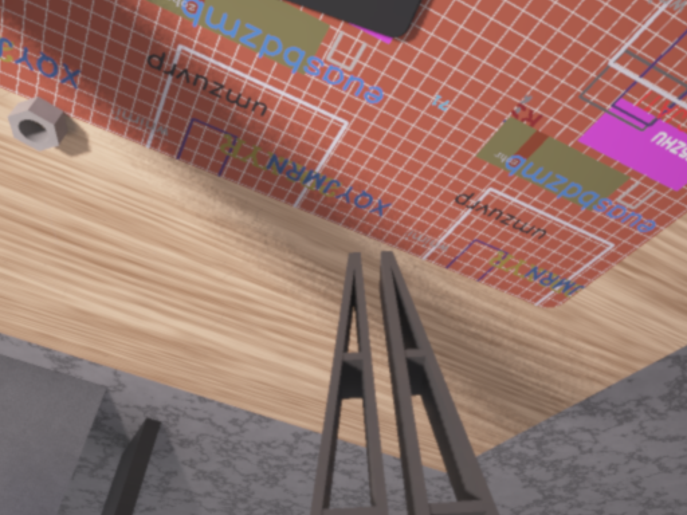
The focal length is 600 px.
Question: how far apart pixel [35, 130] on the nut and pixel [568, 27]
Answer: 0.372m.

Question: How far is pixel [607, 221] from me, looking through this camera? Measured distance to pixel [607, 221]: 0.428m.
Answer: 0.428m.

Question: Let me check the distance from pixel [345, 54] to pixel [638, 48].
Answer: 0.163m.

